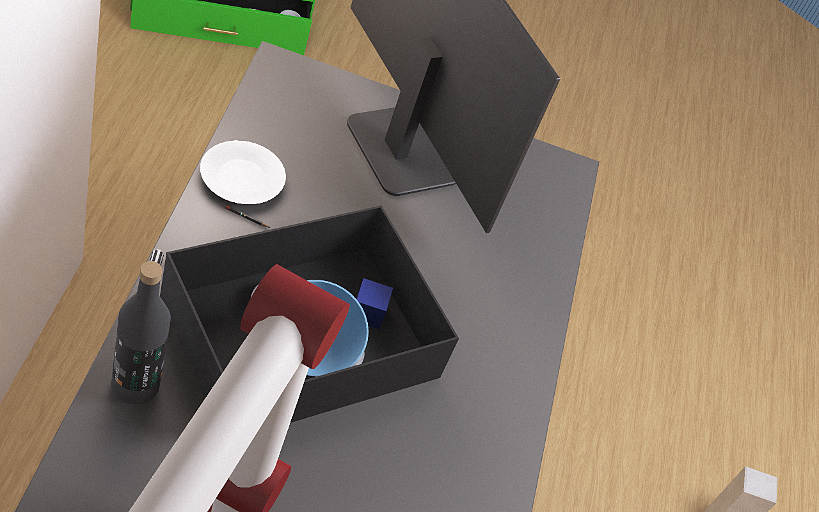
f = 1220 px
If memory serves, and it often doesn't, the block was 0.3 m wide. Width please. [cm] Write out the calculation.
Depth ≈ 209.8 cm
Edges: (356, 298), (386, 308)
Apparent size = √((386 − 356)² + (308 − 298)²) = 32 px
Physical size = depth × apparent size / focal length = 209.8 × 32 / 1220 = 5.5 cm
